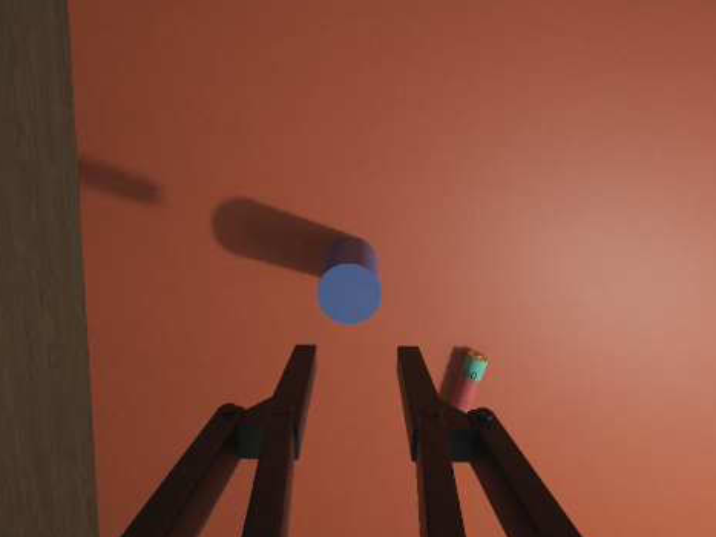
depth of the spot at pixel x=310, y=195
25.1 centimetres
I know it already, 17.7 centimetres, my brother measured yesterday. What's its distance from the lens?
17.7 centimetres
